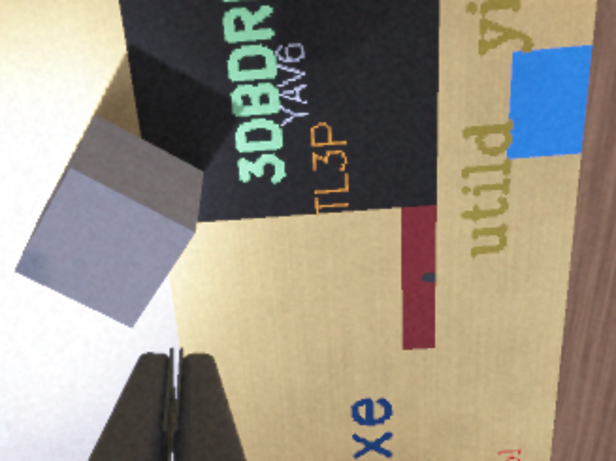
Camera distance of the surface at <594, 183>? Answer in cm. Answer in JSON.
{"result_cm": 23}
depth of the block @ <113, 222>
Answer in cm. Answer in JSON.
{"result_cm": 19.1}
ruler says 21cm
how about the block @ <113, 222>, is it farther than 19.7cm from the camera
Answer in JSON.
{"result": true}
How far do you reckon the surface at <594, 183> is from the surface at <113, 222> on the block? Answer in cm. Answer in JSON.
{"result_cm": 13.8}
